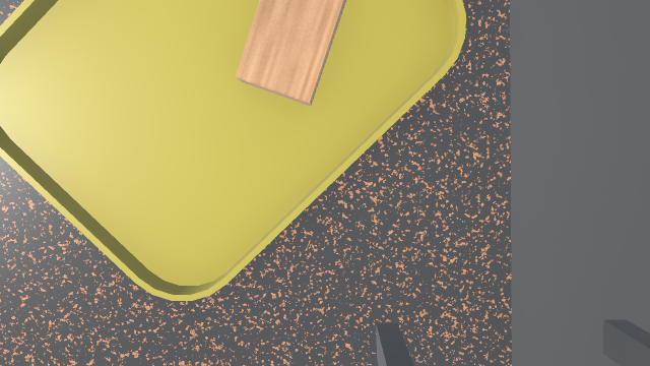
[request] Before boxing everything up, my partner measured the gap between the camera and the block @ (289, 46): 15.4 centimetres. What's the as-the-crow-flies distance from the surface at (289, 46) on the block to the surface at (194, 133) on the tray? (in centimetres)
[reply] 5.2 cm.
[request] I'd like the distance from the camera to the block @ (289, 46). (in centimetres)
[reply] 15.4 cm.
